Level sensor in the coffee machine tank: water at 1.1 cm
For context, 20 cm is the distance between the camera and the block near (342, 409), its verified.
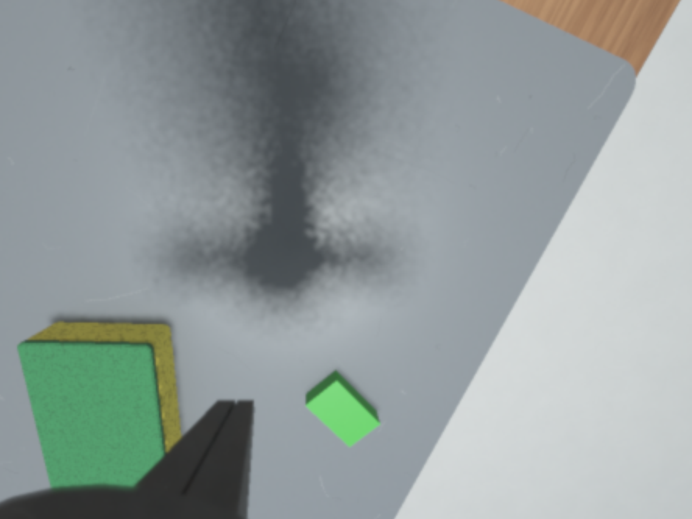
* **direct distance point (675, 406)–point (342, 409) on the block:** 117.1 cm
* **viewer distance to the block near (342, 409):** 20 cm
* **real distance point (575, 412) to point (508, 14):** 105.5 cm
